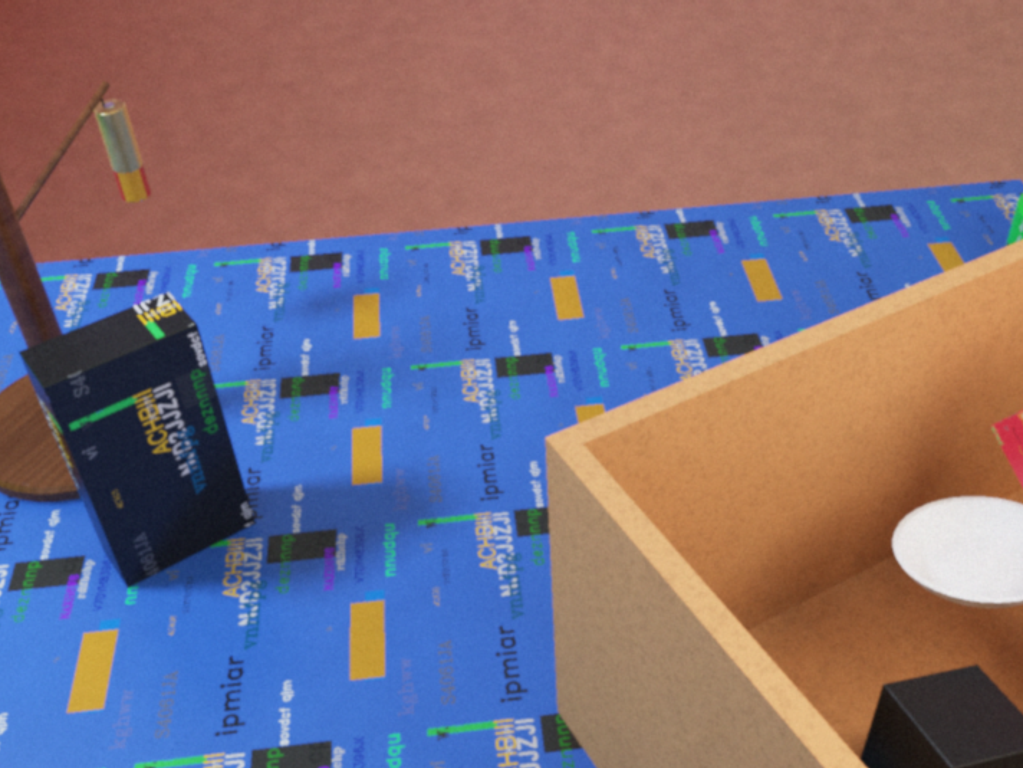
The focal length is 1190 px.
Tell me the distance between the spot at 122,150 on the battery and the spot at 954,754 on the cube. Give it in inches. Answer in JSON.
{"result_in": 26.1}
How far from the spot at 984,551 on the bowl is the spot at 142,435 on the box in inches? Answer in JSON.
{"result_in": 19.1}
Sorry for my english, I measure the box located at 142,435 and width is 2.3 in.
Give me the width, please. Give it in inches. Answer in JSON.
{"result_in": 2.3}
